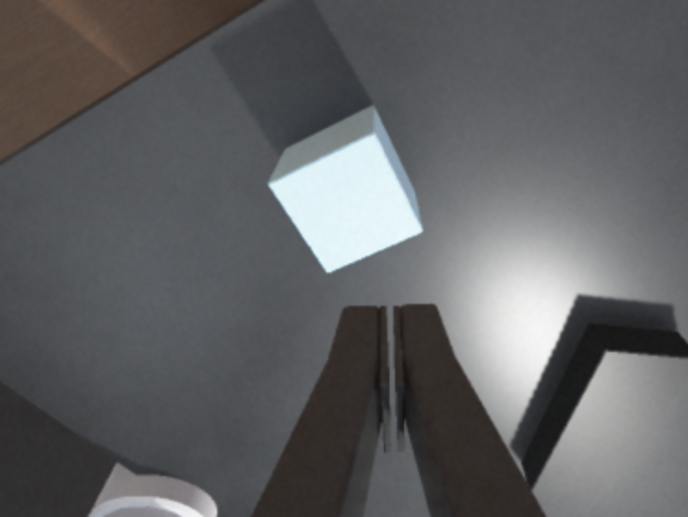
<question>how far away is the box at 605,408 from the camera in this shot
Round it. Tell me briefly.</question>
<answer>Roughly 27 cm from the viewpoint.</answer>
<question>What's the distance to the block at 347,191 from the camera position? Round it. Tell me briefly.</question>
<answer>Maybe 19 cm.</answer>
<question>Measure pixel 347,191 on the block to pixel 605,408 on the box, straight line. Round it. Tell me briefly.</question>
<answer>My estimate is 23 cm.</answer>
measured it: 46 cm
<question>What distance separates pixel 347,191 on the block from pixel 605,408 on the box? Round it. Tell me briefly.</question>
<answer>Straight line: 46 cm.</answer>
